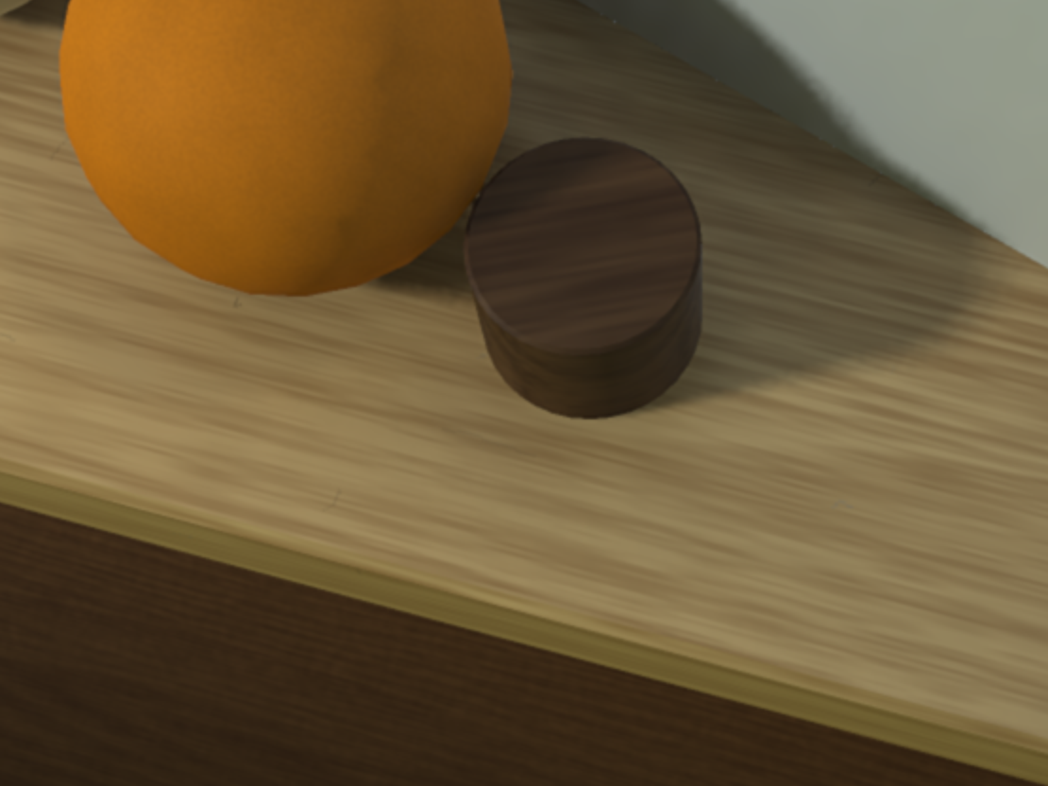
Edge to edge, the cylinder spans 39mm.
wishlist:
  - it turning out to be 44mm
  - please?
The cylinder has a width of 39mm.
